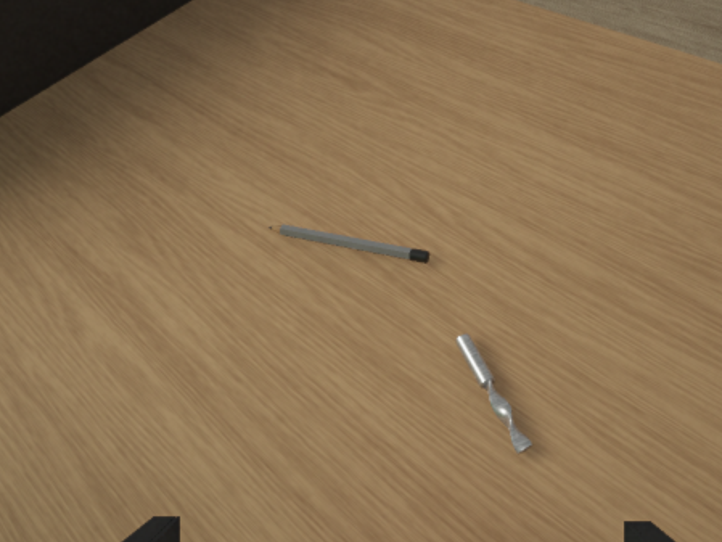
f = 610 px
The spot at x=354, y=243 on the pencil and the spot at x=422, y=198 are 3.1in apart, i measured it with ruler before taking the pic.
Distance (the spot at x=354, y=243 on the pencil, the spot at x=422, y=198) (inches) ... 3.1
